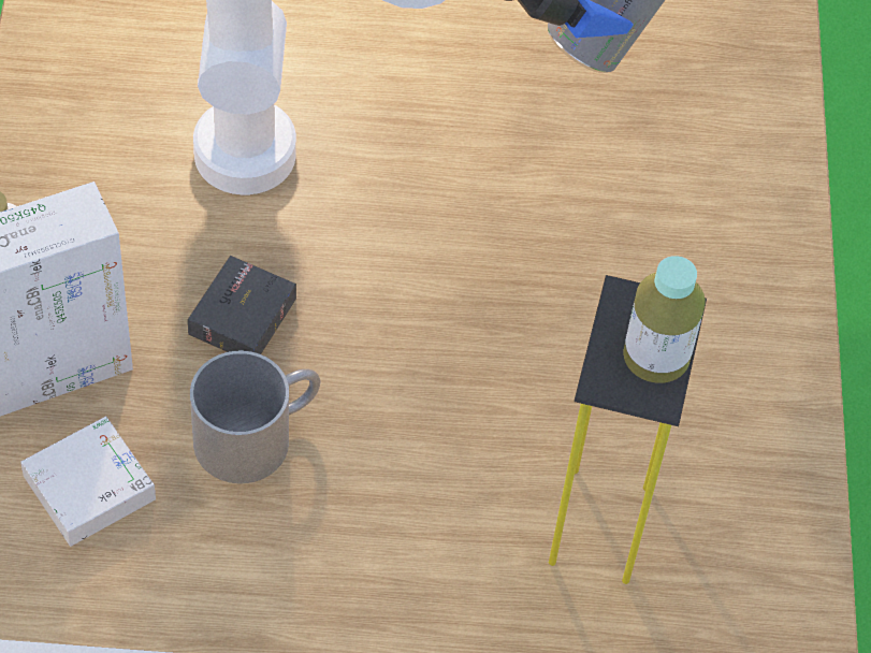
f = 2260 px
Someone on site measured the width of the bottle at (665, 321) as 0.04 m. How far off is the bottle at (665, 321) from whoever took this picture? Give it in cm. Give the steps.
Physical size ≈ 4.0 cm, as given
Edges: (633, 311), (698, 326)
Size in pixels = √((698 − 633)² + (326 − 311)²) = 67 px
Depth = focal length × physical size ÷ size in pixels = 2260 × 4.0 ÷ 67 = 134.9 cm
